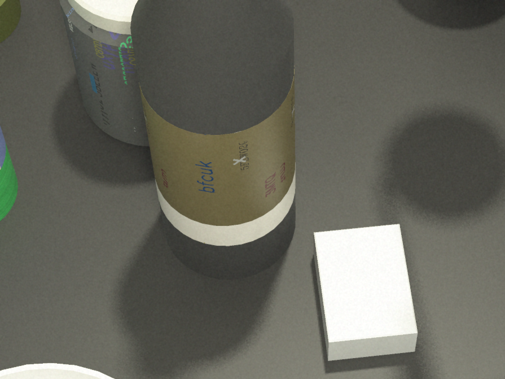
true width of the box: 1.9 in.
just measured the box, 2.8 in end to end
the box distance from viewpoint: 31.7 in.
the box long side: 2.8 in.
